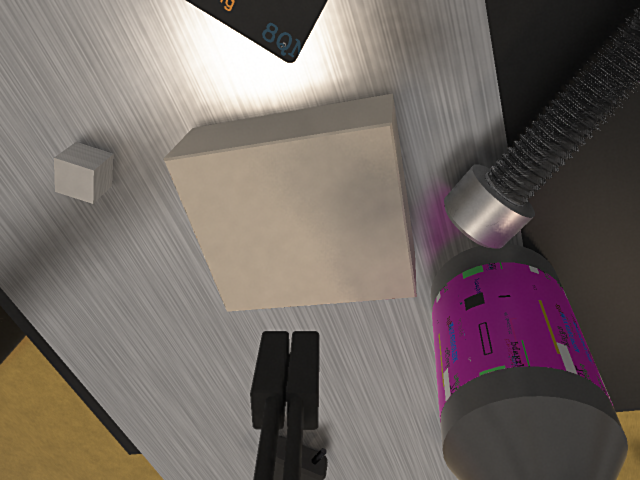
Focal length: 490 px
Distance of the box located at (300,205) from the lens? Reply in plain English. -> 19.1 cm from the camera.
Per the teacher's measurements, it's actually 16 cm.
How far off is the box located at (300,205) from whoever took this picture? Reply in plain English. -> 16 cm, going by the figure you gave.
